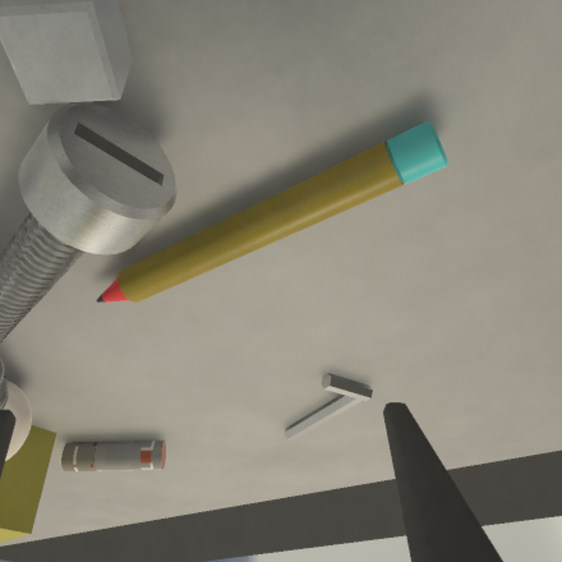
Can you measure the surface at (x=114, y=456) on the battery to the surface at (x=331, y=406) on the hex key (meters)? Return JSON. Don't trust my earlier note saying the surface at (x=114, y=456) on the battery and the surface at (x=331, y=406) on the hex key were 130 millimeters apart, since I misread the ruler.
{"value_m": 0.146}
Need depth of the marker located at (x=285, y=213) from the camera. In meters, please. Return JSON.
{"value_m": 0.156}
